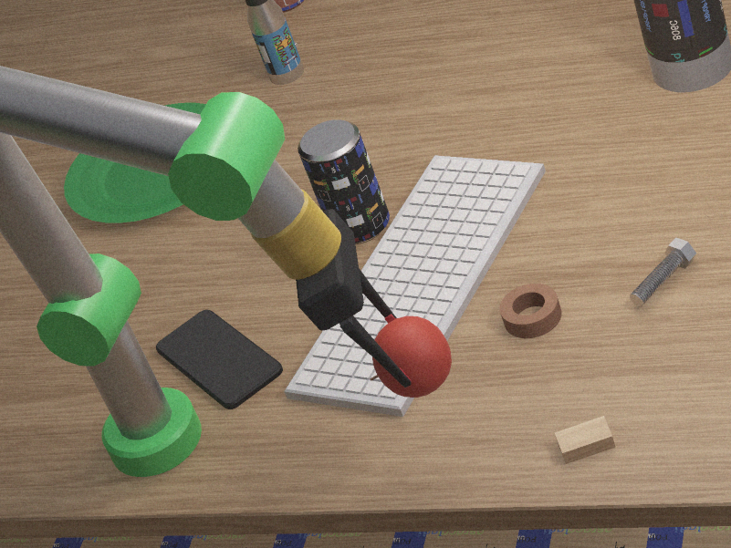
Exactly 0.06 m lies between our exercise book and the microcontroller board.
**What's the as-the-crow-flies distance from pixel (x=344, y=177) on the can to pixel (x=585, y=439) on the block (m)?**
0.42 m.

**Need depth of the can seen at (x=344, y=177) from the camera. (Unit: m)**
2.01 m.

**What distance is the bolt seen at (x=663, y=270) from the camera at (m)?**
1.88 m.

